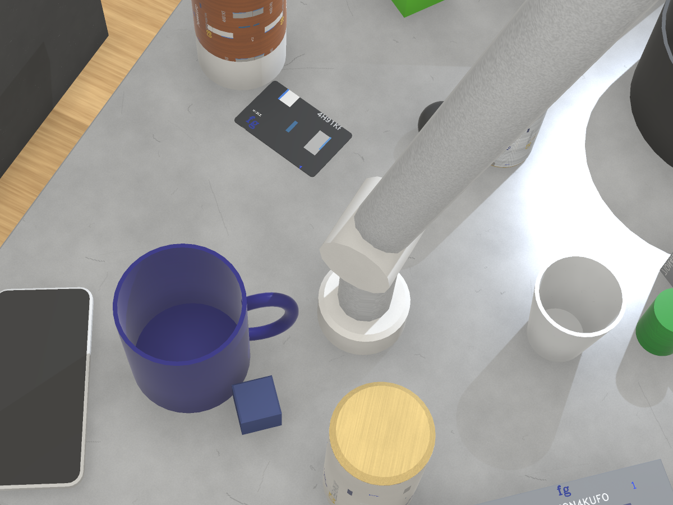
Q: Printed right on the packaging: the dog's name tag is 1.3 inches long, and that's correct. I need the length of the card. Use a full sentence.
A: The overall length of the card works out to 3.3 inches.
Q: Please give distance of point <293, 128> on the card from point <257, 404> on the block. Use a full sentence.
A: As the crow flies, point <293, 128> on the card to point <257, 404> on the block is 9.9 inches.
